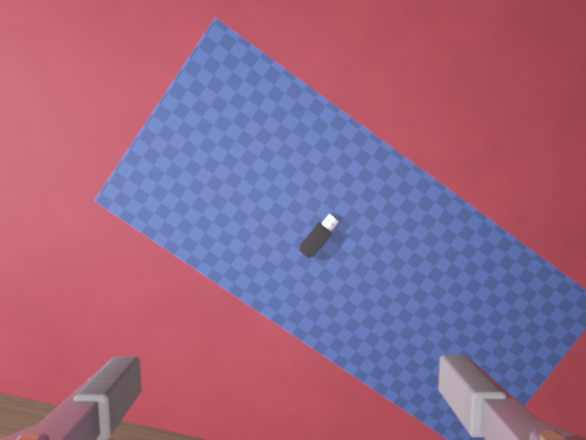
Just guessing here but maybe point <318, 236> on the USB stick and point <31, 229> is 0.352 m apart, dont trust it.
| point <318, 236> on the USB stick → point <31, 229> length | 0.278 m |
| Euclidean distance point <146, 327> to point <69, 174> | 0.167 m |
